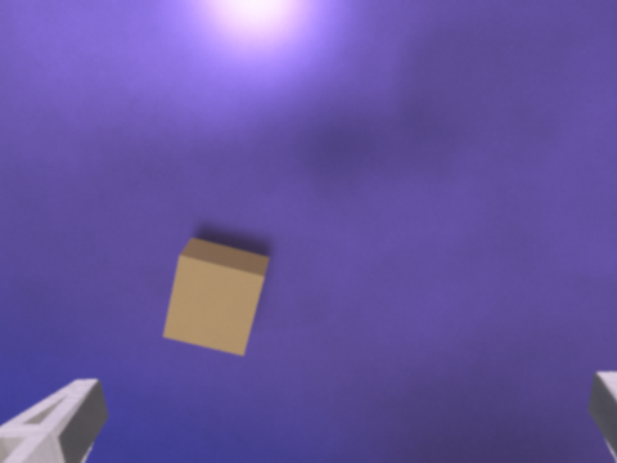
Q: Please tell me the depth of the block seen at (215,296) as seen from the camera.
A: roughly 8.1 in
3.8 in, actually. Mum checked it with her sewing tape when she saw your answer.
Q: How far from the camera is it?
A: 3.8 in
